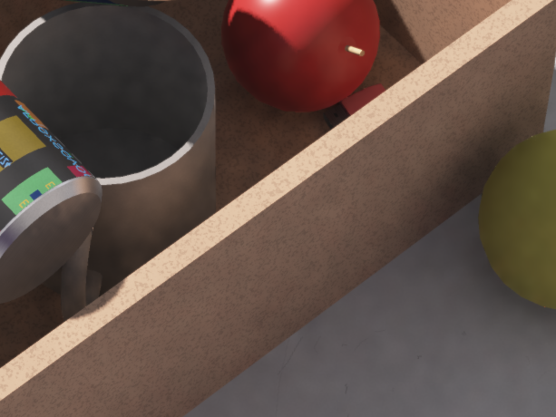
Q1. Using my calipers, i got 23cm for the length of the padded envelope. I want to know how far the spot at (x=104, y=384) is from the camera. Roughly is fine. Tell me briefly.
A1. I'd say 114cm.

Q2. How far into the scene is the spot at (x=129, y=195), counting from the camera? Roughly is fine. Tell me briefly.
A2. 117cm or so.

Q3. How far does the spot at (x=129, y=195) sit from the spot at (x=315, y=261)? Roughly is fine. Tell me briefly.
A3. 9cm or so.

